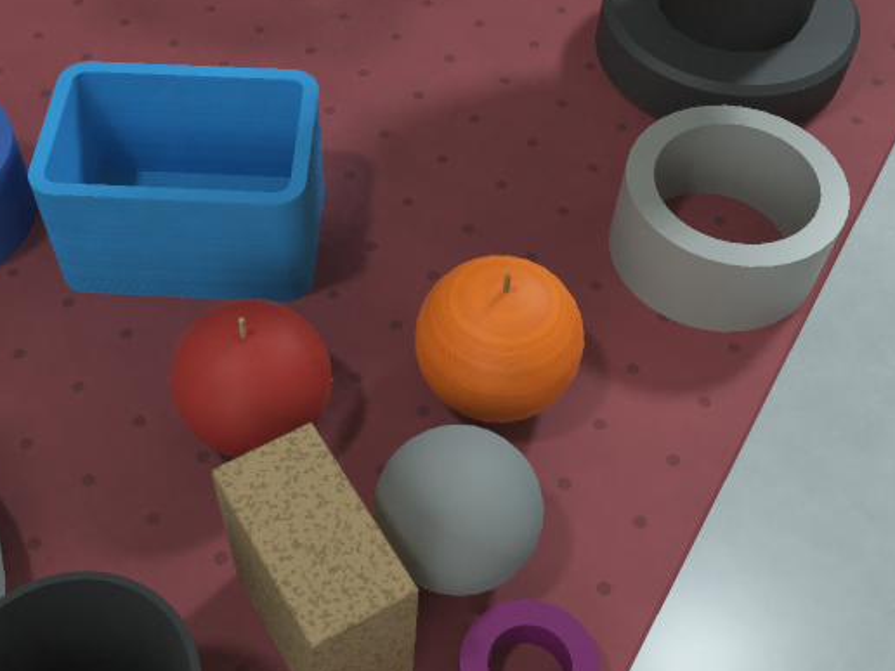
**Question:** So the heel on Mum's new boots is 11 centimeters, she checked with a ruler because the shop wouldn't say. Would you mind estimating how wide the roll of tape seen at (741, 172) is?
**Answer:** 9.6 centimeters.

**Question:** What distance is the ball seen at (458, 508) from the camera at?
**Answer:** 41.8 centimeters.

